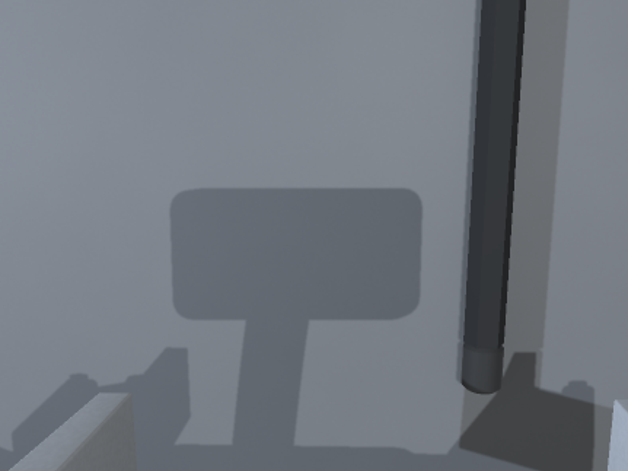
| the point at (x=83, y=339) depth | 150 mm |
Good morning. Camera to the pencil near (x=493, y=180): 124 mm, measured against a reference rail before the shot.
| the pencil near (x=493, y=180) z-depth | 124 mm |
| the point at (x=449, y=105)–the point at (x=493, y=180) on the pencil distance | 22 mm |
